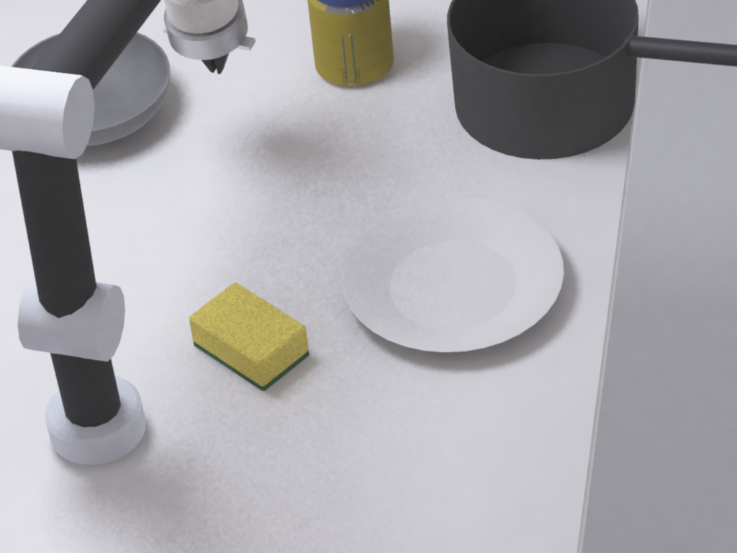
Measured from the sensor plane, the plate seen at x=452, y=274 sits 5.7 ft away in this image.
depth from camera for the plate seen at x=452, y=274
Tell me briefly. No need to estimate: it's 5.7 ft.
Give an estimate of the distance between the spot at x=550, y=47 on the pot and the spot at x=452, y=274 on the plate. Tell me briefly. I get 0.9 ft.
